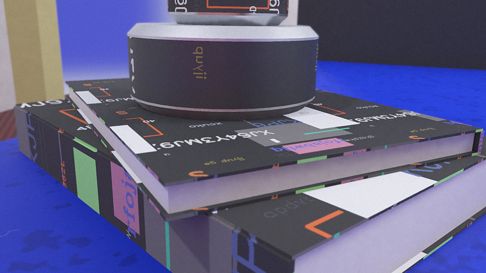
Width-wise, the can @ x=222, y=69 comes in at 3.5 cm.
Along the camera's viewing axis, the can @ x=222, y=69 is 15.8 cm out.
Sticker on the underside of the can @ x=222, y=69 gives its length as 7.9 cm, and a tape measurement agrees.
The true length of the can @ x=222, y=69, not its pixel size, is 7.9 cm.
